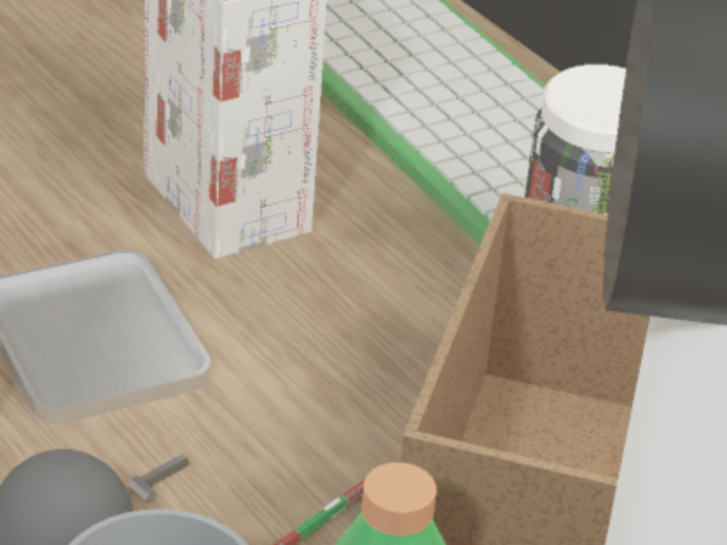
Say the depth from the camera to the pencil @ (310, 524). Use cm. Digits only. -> 104
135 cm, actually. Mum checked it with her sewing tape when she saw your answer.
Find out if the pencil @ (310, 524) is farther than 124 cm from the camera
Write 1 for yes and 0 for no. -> 1
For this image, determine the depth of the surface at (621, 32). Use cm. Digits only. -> 202
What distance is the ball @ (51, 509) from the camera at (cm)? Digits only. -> 125
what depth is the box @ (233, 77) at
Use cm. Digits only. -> 149
